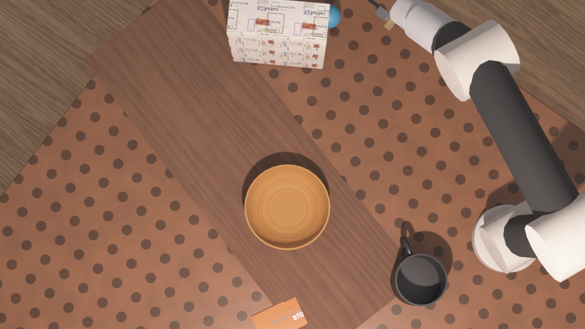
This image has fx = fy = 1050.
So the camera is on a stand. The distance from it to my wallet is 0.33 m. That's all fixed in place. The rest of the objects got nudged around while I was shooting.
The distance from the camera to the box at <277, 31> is 1.7 m.
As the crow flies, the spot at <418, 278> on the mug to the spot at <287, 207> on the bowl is 0.26 m.
